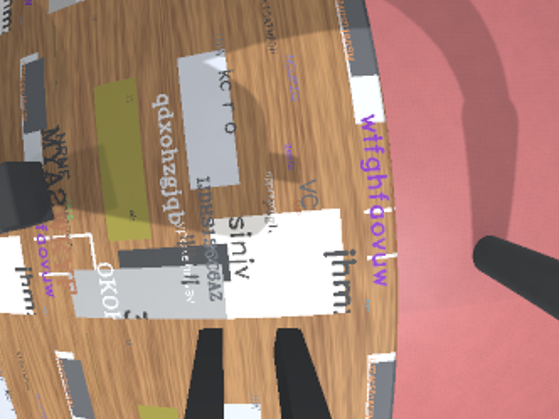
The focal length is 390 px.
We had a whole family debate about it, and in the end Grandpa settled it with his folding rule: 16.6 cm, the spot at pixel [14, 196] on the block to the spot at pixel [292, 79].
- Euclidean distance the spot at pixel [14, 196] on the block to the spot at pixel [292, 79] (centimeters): 16.6
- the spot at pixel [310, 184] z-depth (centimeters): 20.2
